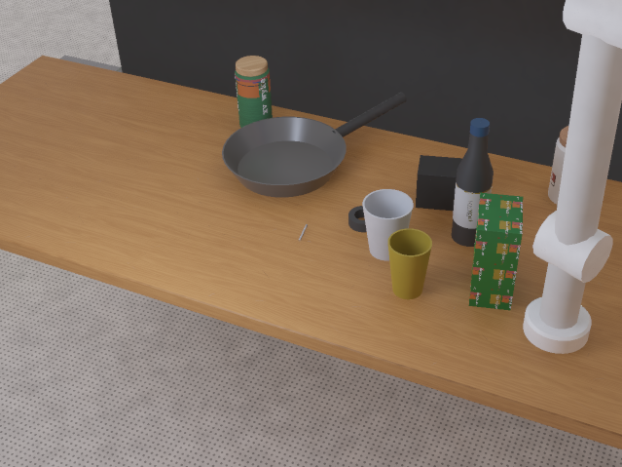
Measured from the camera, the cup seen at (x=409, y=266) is 1.4 m away.
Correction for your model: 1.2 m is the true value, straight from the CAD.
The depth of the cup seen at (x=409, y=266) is 1.2 m.
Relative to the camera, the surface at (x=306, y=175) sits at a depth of 1.5 m.
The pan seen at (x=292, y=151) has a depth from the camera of 1.5 m.
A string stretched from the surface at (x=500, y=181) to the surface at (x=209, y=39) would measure 0.8 m.
